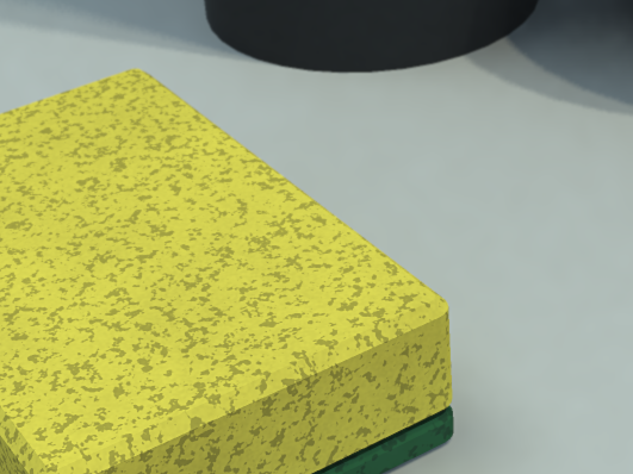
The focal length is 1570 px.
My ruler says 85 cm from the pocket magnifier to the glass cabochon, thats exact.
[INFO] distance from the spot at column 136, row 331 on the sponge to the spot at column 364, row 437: 4 cm
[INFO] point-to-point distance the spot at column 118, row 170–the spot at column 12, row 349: 5 cm
